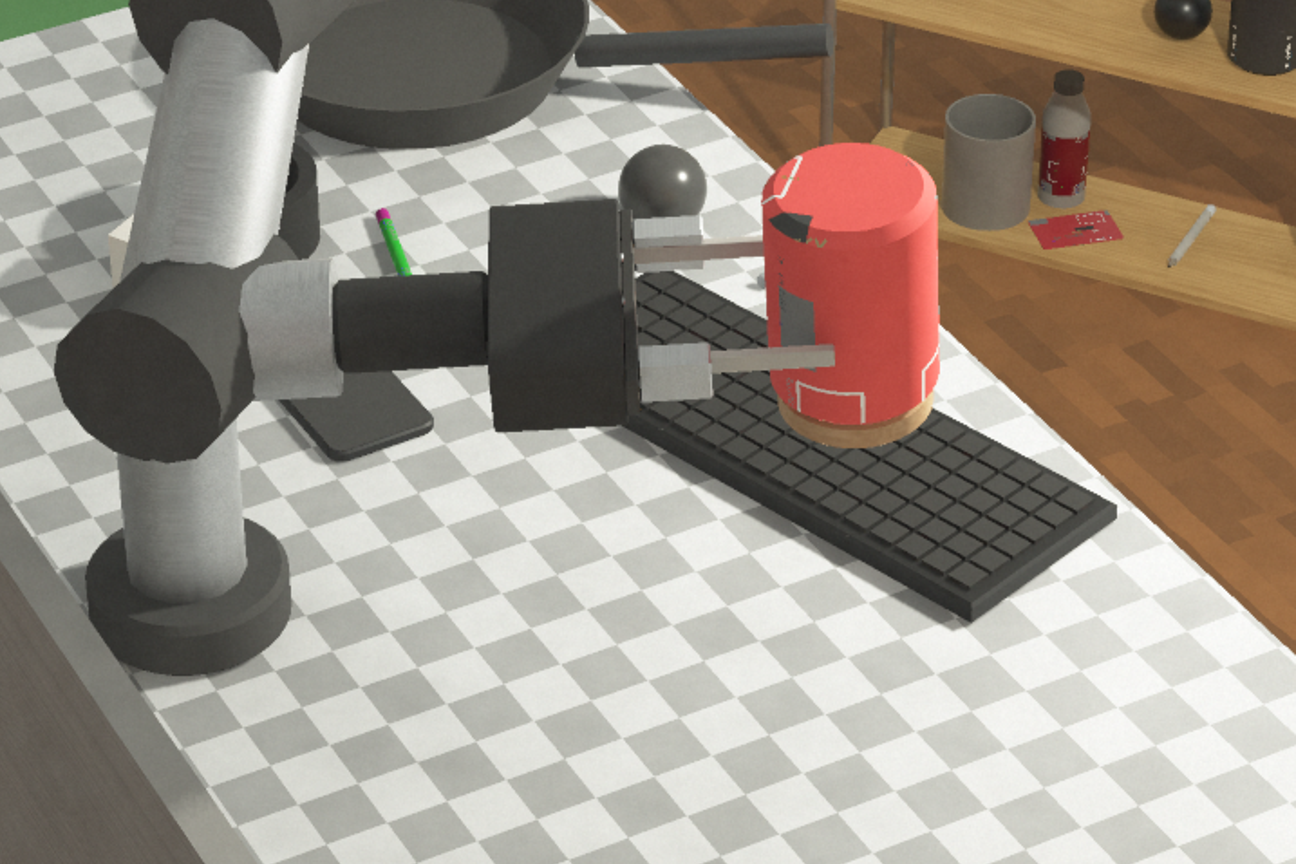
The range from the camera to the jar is 1.89 meters.
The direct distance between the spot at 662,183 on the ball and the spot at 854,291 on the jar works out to 0.66 meters.
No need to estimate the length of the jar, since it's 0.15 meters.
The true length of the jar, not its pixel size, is 0.15 meters.
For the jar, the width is 0.08 meters.
